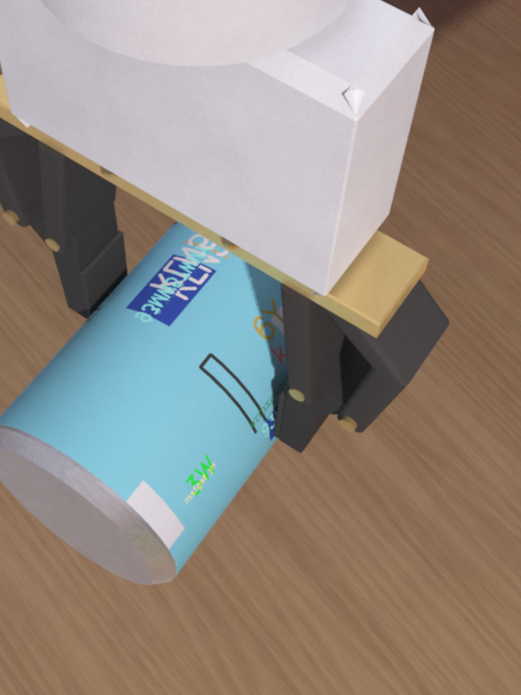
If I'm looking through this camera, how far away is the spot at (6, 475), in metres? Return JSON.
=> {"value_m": 0.308}
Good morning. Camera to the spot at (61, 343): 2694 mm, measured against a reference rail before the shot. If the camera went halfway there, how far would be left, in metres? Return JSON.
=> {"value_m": 1.347}
